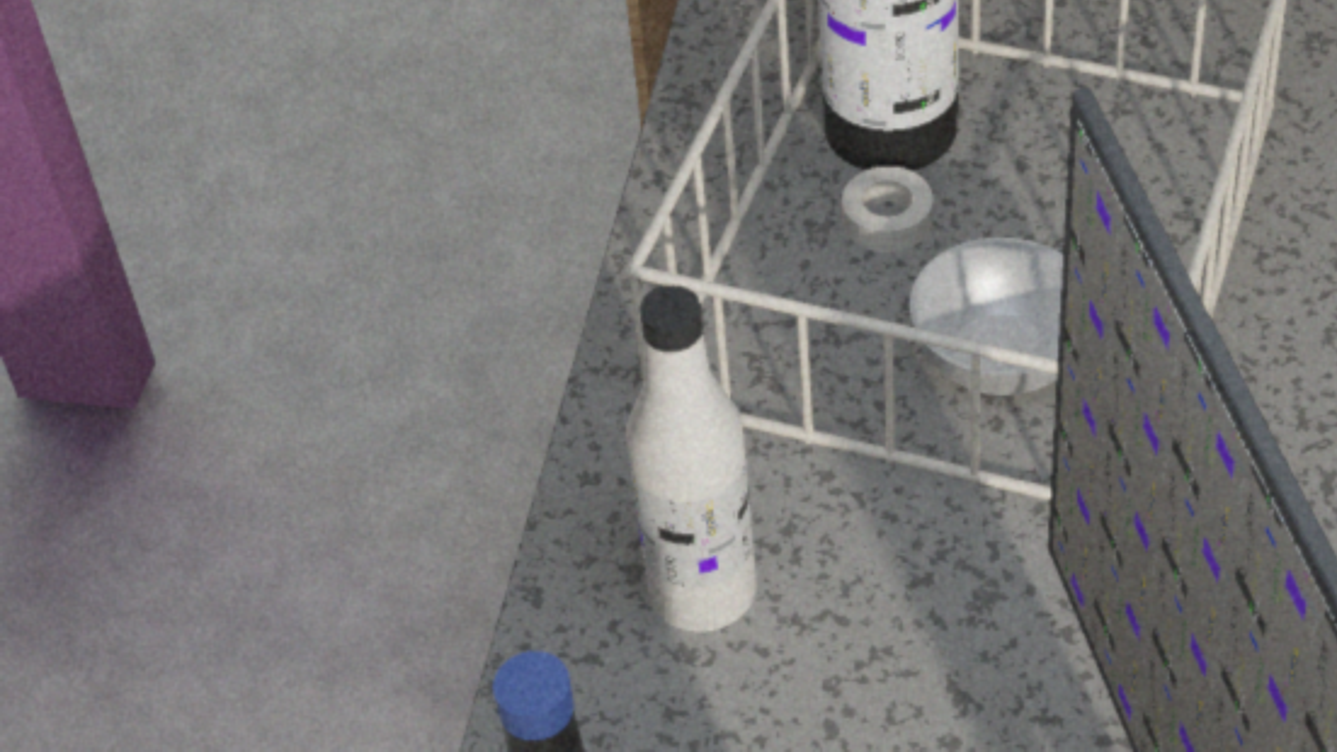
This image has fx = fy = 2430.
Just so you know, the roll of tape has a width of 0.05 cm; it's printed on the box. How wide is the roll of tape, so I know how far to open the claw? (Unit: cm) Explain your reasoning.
0.05 cm can't be right, so I'll go by the picture.
Distance ~ 152.3 cm
Endpoints: (843, 209), (930, 209)
Span in pixels = 930 - 843 = 87 px
Real span = distance * span in pixels / focal length = 152.3 * 87 / 2430 = 5.5 cm
